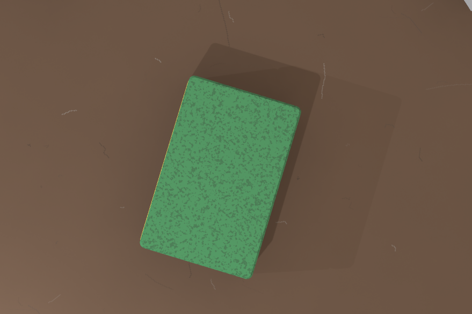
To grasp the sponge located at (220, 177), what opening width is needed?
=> 6.2 cm.
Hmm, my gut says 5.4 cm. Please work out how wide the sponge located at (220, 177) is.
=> 6.2 cm.
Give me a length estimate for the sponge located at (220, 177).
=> 9.5 cm.
